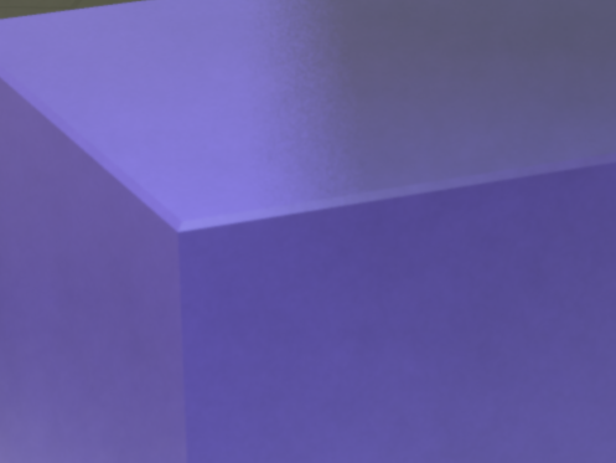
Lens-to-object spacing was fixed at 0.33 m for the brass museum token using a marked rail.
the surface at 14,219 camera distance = 0.36 m
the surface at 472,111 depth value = 0.34 m
